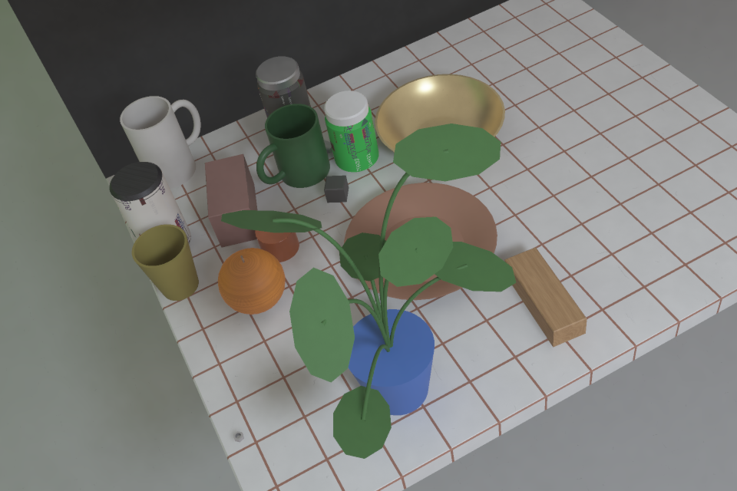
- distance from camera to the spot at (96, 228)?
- Approx. 2184 millimeters
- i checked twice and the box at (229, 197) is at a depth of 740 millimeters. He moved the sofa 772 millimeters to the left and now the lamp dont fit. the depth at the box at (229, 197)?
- 740 millimeters
